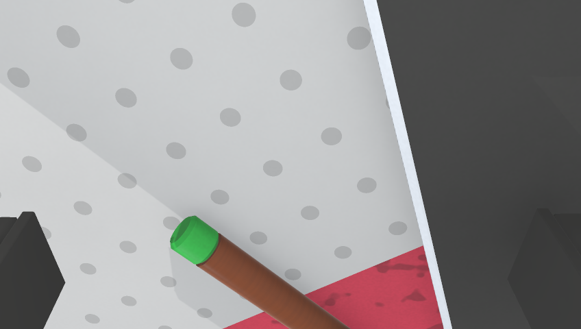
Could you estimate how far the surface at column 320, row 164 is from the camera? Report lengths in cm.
10.5
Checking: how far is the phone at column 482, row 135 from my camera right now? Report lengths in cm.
8.9
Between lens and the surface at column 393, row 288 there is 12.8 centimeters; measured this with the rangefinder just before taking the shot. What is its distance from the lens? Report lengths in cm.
12.8
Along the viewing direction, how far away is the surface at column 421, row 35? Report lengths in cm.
7.9
